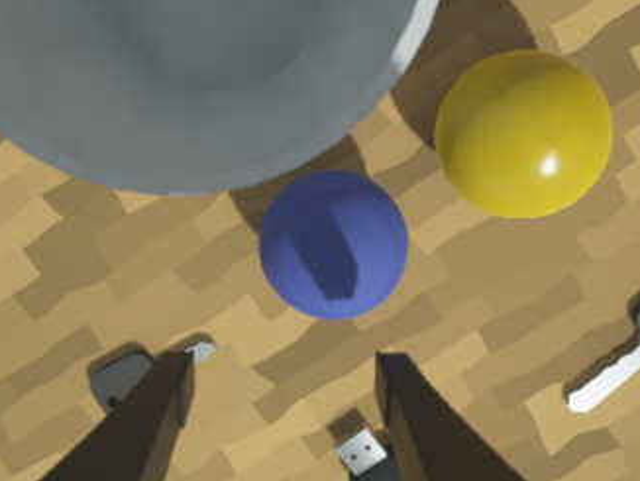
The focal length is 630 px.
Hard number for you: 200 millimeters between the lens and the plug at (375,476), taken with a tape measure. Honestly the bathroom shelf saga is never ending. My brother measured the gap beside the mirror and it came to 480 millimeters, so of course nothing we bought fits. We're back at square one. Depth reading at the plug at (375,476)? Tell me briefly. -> In camera coordinates, the plug at (375,476) has a depth of 200 millimeters.
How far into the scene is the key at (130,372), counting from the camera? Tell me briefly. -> The key at (130,372) has a depth from the camera of 192 millimeters.
